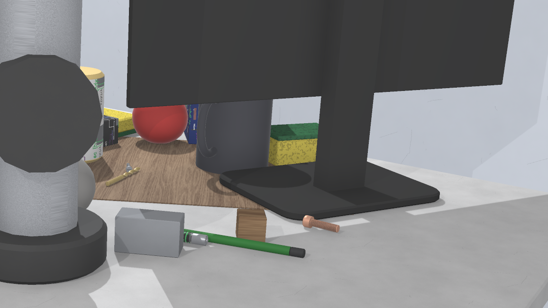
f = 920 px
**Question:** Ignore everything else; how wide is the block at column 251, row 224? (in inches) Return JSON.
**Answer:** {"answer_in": 1.1}

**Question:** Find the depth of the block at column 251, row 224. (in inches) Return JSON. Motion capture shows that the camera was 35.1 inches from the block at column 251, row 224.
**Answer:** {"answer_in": 35.1}

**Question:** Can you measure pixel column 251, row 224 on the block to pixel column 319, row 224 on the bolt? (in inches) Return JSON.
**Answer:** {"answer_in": 3.5}

